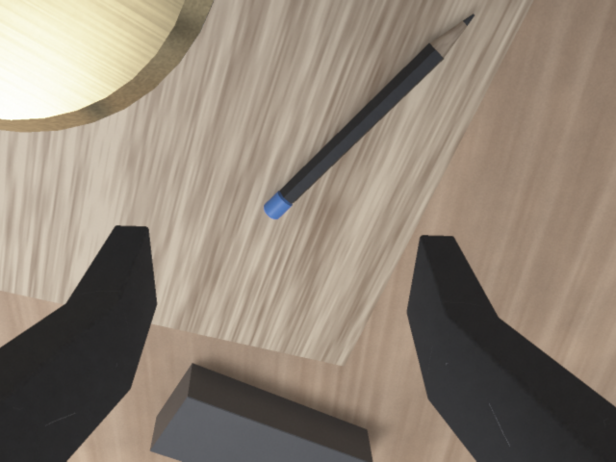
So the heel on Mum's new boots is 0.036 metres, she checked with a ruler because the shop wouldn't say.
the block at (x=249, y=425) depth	0.276 metres.
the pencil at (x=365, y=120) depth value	0.212 metres.
